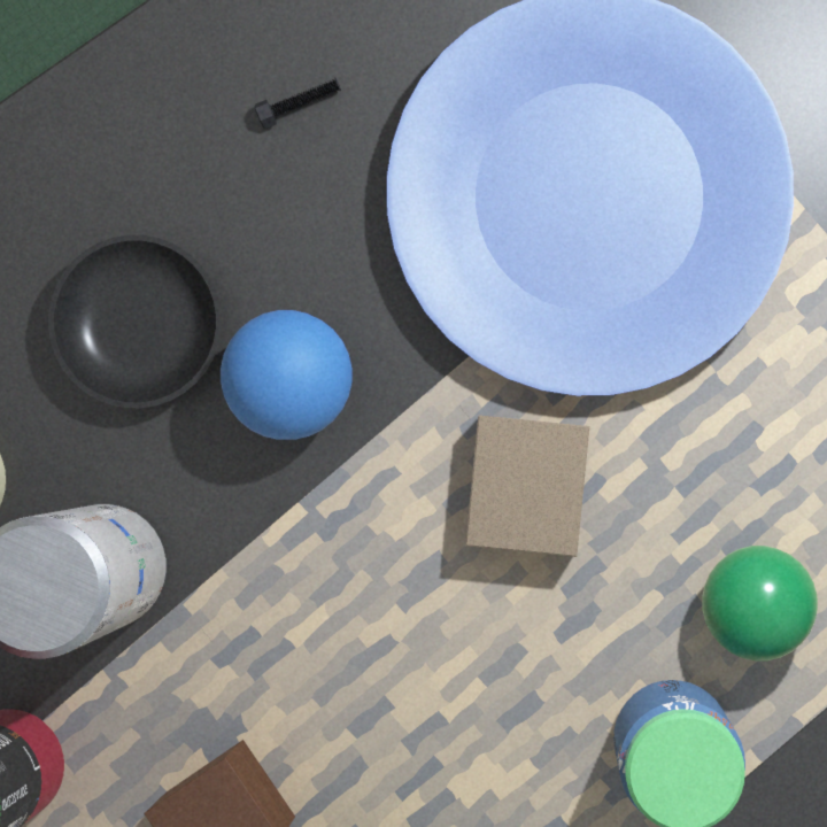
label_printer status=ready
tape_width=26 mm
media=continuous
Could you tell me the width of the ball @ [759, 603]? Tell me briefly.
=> 57 mm, roughly.
